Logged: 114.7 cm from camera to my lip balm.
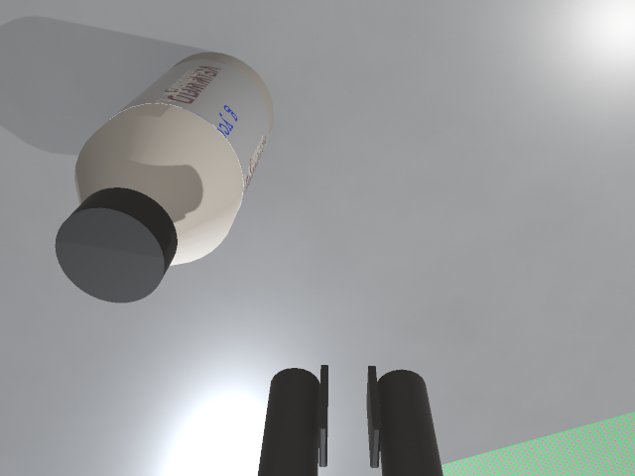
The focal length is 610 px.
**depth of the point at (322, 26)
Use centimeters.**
Its depth is about 26 cm.

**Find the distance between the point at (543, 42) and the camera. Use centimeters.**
Around 25.6 cm.

